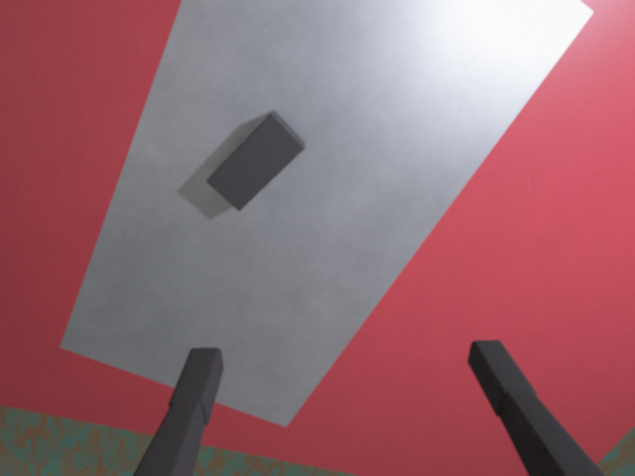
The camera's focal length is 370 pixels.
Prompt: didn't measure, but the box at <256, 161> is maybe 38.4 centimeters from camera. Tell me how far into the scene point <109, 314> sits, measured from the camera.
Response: About 41.5 centimeters

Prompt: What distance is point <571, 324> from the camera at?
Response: About 44.3 centimeters

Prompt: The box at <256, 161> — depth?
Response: About 31.9 centimeters

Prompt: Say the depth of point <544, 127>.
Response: About 34.5 centimeters

